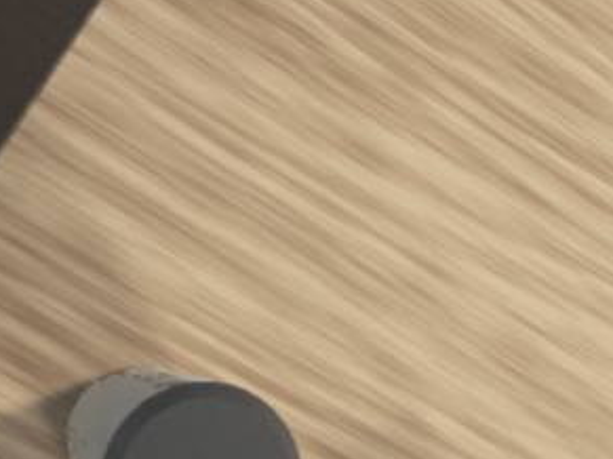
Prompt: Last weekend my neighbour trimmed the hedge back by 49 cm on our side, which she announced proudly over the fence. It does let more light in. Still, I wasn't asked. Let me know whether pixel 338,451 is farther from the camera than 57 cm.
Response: No.

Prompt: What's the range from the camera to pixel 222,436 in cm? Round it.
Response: 22

